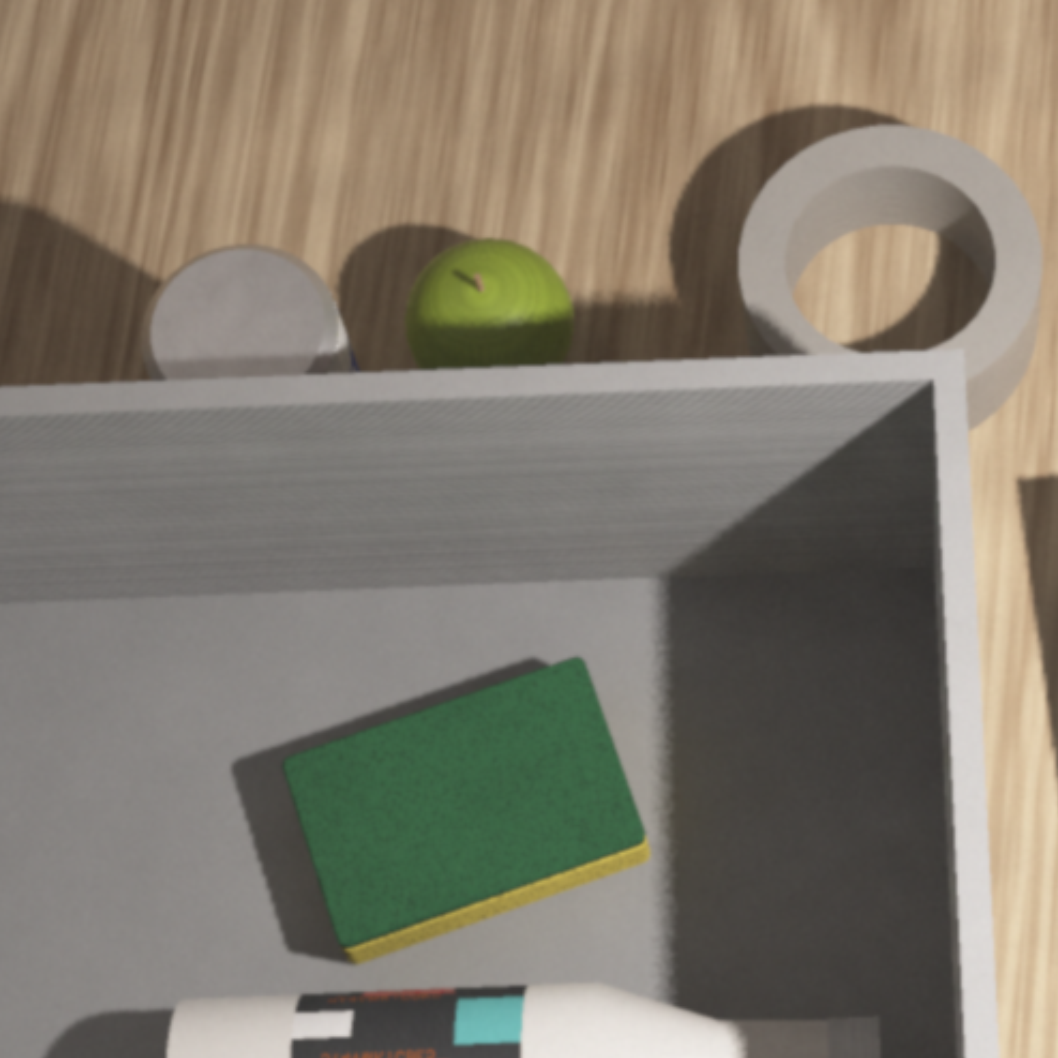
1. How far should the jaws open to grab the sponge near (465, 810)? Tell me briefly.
The true width of the sponge near (465, 810) is 0.08 m.
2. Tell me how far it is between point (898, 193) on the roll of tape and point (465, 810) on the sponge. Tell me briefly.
Straight-line distance, point (898, 193) on the roll of tape to point (465, 810) on the sponge: 0.28 m.
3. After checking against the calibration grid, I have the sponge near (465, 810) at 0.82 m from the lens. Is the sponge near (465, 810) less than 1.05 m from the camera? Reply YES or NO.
YES
